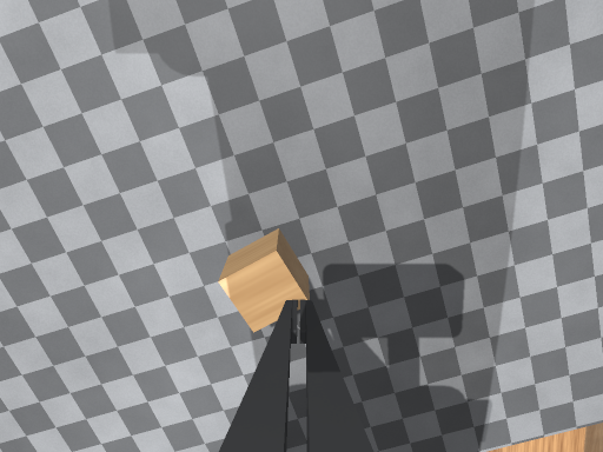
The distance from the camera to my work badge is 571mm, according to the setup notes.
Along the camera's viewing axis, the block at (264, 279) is 174mm out.
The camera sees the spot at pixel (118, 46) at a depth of 171mm.
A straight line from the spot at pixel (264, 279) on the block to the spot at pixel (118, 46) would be 113mm long.
